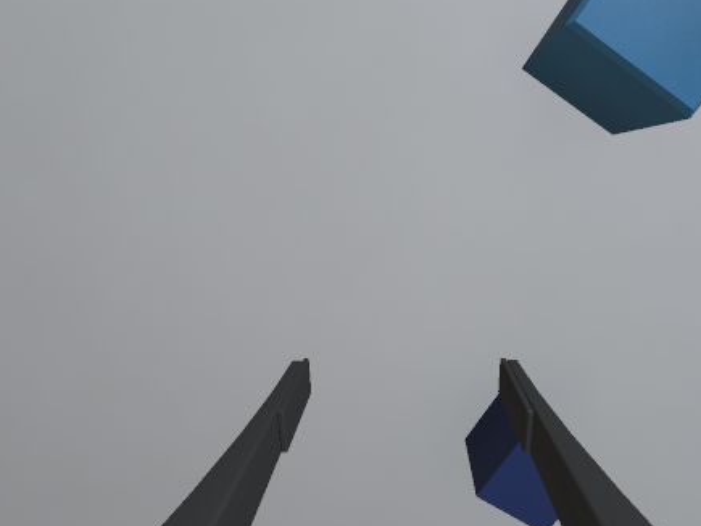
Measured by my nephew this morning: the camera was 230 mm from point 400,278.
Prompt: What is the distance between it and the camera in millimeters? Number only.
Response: 230

